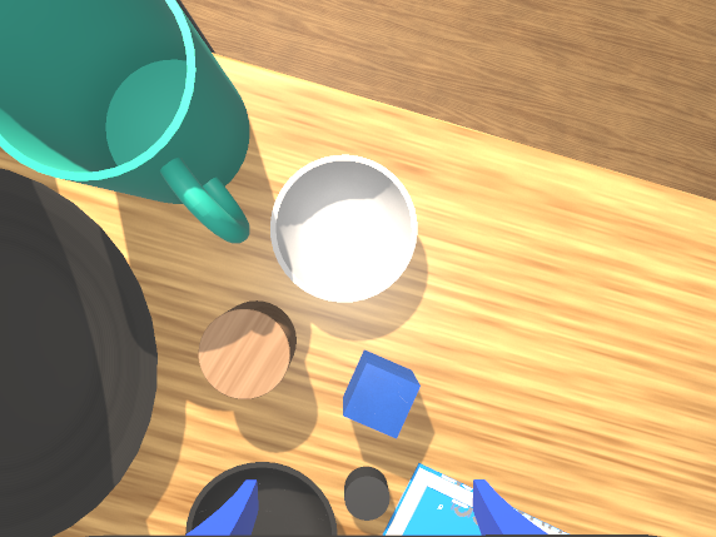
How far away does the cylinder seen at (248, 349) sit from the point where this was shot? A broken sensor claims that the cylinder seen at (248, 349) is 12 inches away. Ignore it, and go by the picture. 9.1 inches, roughly.
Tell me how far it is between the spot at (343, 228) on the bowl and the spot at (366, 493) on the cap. About 5.8 inches, straight-line.
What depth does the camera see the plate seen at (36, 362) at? 10.2 inches or so.
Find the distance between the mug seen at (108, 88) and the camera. Looks like 9.6 inches.
